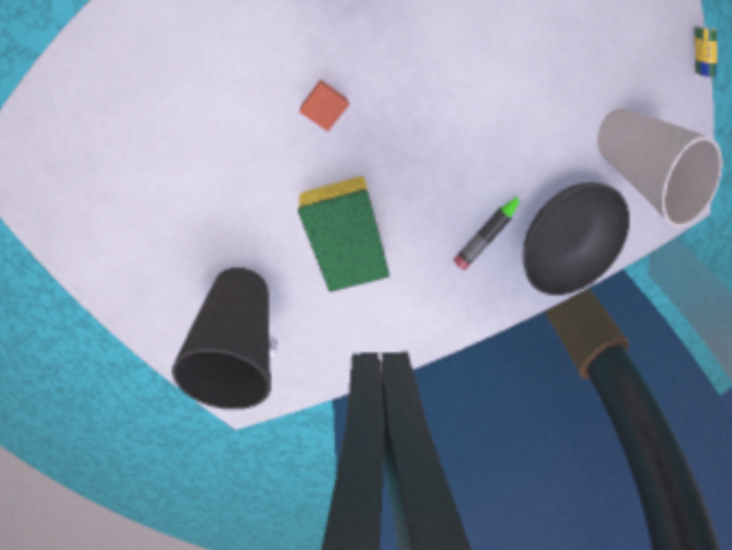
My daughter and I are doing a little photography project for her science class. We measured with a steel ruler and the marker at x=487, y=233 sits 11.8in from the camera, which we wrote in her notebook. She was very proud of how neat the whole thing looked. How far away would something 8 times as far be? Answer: 94.4in.
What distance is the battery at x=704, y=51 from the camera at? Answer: Around 7.9in.
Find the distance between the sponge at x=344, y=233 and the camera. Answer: Around 10.5in.
